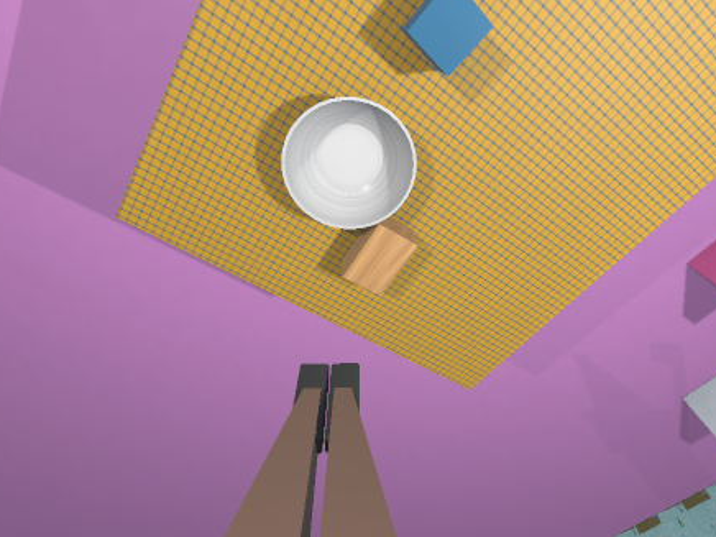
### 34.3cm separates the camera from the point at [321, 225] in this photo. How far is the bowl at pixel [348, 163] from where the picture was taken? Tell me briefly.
31.1cm from the camera.

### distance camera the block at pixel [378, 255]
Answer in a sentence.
It's 32.5cm away.

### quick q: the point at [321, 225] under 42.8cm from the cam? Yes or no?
Yes

